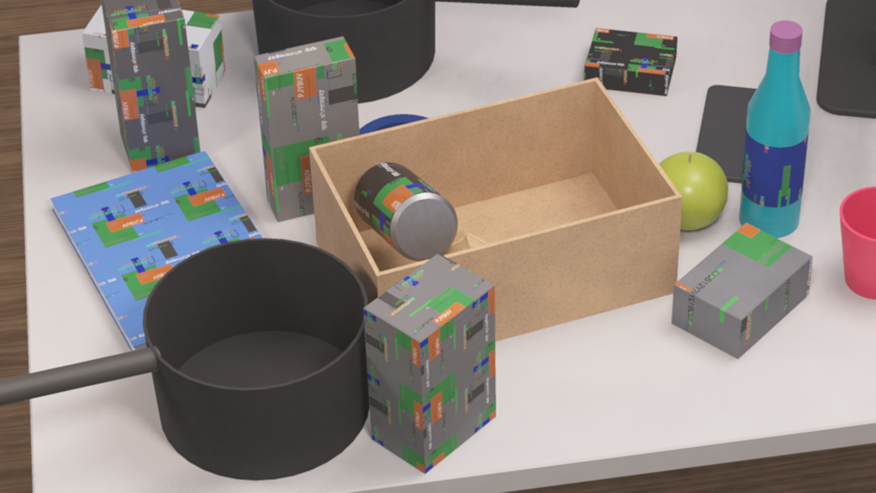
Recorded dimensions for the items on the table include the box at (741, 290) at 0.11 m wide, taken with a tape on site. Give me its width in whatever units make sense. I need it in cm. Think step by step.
Real size ≈ 11.0 cm (as stated)
There's nothing to calculate: the width is 11.0 cm.
